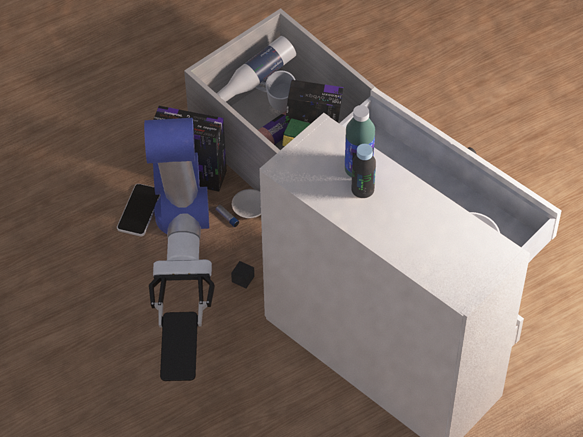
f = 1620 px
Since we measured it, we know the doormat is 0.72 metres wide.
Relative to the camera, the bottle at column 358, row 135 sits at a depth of 3.11 metres.
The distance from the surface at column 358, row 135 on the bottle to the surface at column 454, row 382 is 0.53 metres.
